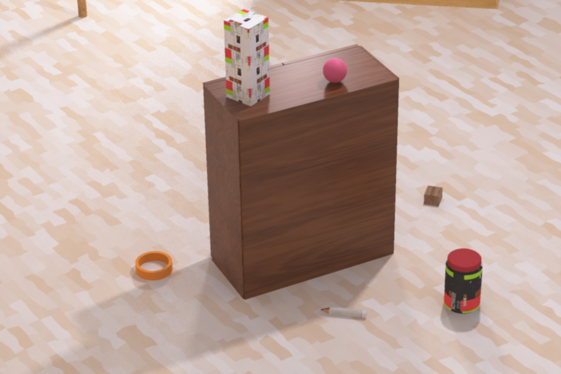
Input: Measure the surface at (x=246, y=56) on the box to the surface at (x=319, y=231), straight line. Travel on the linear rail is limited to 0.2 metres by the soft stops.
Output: about 0.5 metres
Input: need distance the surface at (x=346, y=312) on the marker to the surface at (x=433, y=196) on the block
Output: about 0.5 metres
